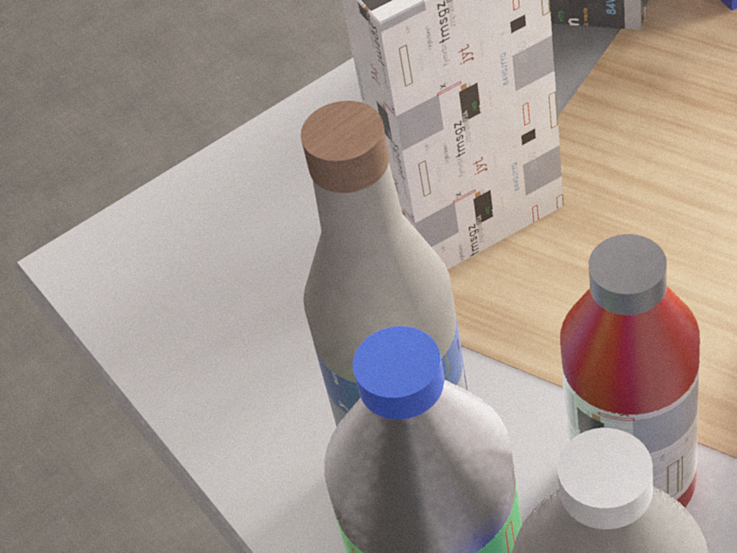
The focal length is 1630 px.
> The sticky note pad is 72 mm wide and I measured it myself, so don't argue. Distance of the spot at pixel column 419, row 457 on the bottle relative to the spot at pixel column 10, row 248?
They're about 1309 mm apart.
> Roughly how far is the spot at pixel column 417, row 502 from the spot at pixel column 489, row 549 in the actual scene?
Roughly 44 mm.
